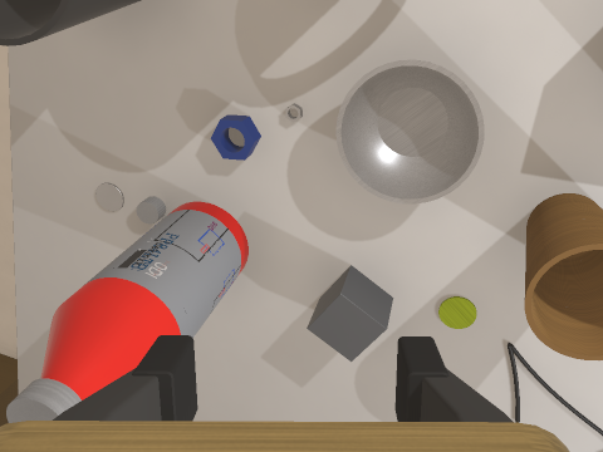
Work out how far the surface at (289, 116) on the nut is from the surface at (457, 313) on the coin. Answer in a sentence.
Between the surface at (289, 116) on the nut and the surface at (457, 313) on the coin, the distance is 17.6 cm.
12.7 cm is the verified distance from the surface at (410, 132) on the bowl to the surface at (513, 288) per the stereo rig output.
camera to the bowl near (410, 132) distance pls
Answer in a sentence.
The bowl near (410, 132) has a depth from the camera of 32.5 cm.
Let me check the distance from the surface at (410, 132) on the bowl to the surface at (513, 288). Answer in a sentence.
The straight-line distance between the surface at (410, 132) on the bowl and the surface at (513, 288) is 12.7 cm.
